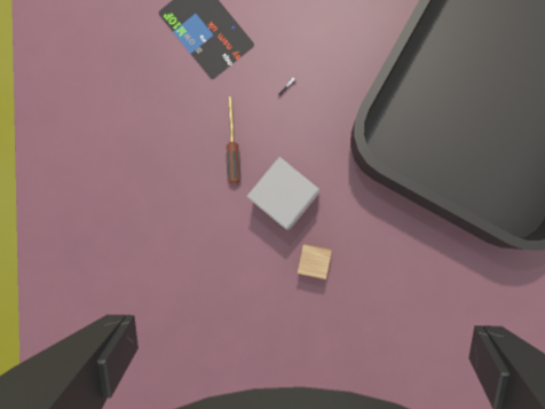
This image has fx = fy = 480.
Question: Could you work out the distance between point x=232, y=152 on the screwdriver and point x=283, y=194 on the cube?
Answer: 7.2 centimetres

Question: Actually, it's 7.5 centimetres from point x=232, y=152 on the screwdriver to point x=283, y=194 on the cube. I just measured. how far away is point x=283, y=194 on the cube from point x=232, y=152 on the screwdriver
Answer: 7.5 centimetres

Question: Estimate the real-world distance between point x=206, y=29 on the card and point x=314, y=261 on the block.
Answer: 25.6 centimetres

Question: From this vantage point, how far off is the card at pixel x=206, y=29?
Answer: 49.2 centimetres

